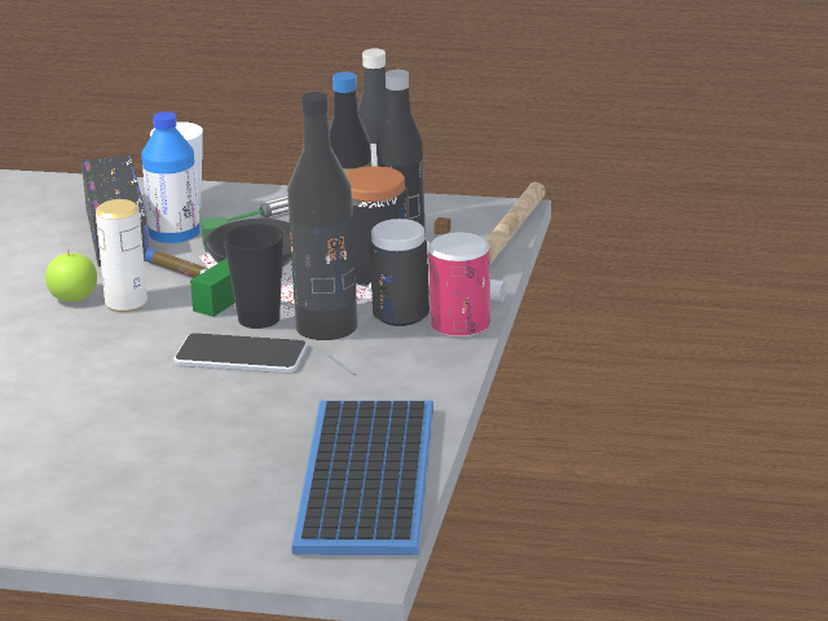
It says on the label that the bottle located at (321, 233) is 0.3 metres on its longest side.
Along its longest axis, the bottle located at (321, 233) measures 0.3 metres.
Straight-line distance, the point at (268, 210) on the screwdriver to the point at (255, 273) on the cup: 0.3 metres.
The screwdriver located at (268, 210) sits 3 metres from the camera.
